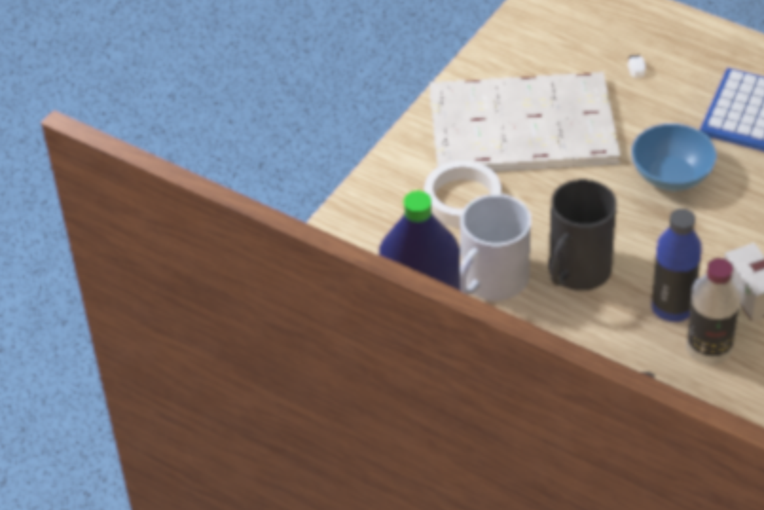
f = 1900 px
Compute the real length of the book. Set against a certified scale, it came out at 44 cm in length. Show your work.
Real size ~ 44.0 cm (as stated)
So the length is 44.0 cm.
